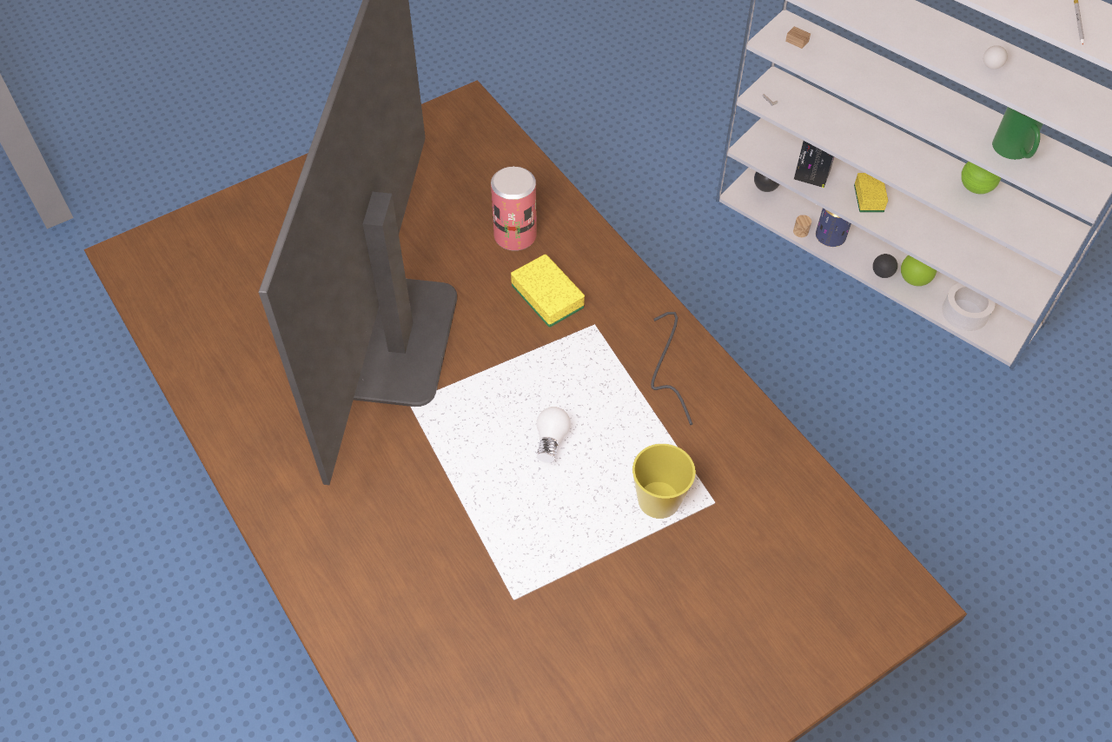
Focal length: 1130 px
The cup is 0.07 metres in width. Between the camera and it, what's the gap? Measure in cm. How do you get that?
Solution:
Physical size = 7.0 cm (from the question)
Endpoints: (634, 480), (693, 480)
Size in the image = 693 − 634 = 59 px
Depth = focal length × physical size / size in the image = 1130 × 7.0 / 59 = 134.1 cm
